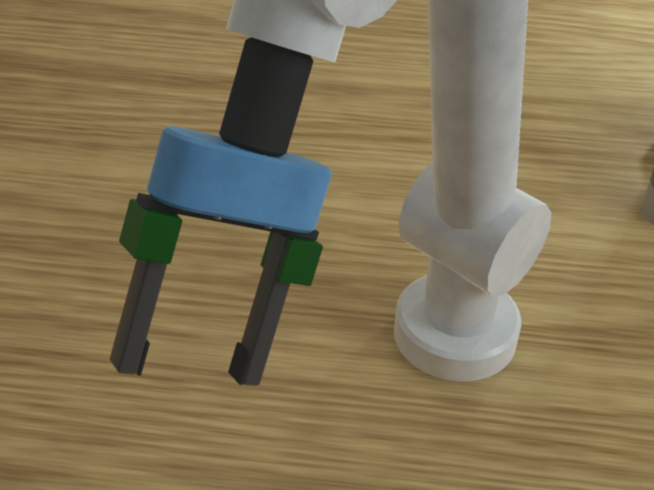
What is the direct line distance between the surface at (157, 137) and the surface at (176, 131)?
Straight line: 59.2 centimetres.
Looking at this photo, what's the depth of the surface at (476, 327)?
The depth is 86.8 centimetres.
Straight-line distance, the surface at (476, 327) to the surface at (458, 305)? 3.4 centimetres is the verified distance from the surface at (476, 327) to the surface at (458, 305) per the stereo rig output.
Straight line: 3.4 centimetres.
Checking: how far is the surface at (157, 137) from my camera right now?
Depth: 115.4 centimetres.
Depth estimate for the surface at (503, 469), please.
The camera is 81.8 centimetres from the surface at (503, 469).
